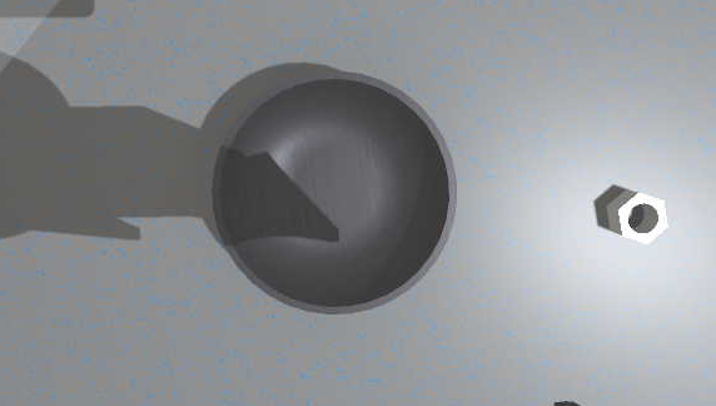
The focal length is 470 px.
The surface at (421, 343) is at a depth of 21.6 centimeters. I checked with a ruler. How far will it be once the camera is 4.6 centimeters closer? It works out to 17 centimeters.
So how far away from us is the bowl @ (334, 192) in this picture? The camera is separated from the bowl @ (334, 192) by 20.2 centimeters.
